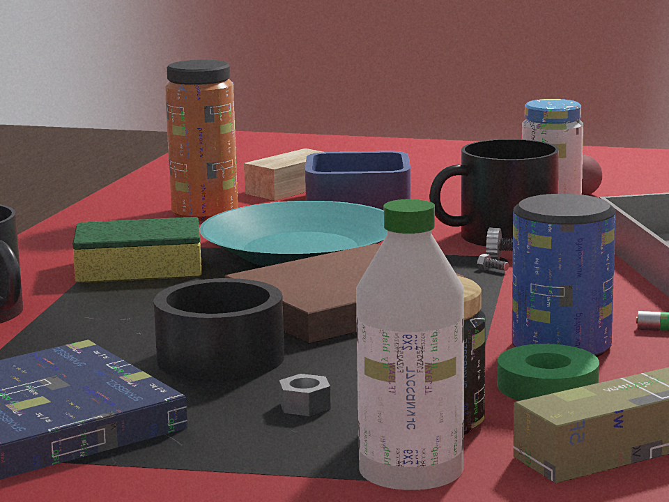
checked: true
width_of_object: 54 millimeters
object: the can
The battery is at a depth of 880 millimeters.
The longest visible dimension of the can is 84 millimeters.
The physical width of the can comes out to 54 millimeters.
